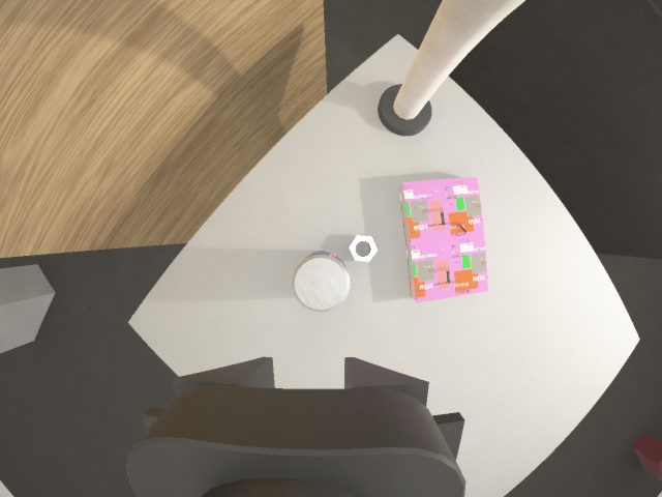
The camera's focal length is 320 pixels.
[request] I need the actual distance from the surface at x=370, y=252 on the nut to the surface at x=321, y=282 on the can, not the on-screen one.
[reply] 0.12 meters
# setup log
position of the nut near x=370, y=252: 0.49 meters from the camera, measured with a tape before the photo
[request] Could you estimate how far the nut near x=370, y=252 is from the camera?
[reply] 0.49 meters
